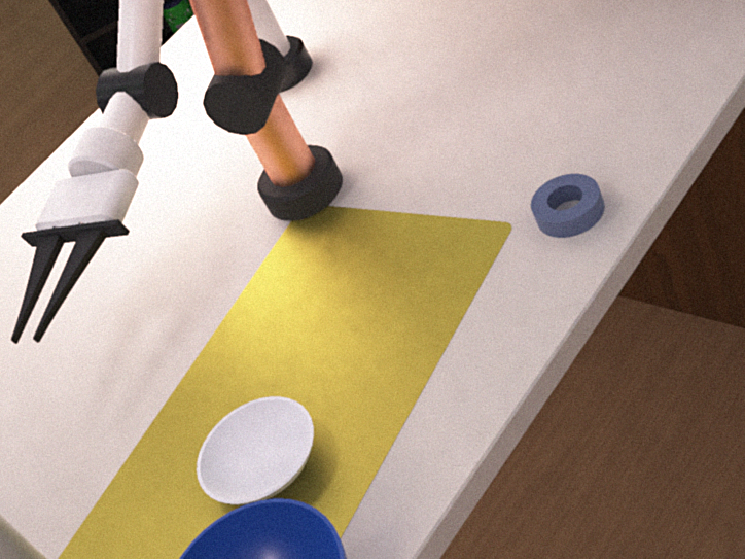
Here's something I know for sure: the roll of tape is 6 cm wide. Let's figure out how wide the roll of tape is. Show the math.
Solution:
Real size ≈ 6.0 cm (as stated)
No estimate is needed, so the answer is 6.0 cm.
